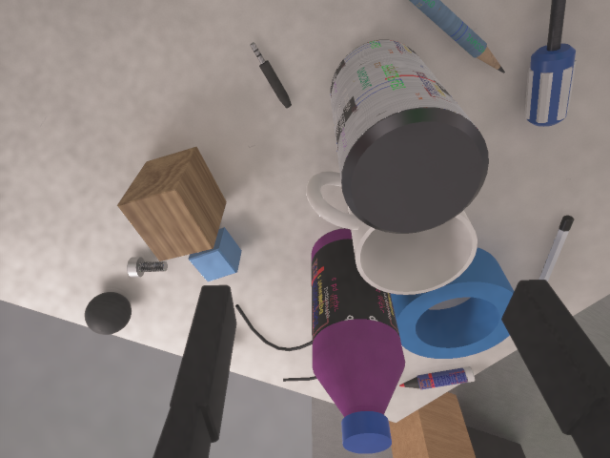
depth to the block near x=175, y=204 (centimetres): 25.4
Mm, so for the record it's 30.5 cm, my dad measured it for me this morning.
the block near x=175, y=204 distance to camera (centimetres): 30.5
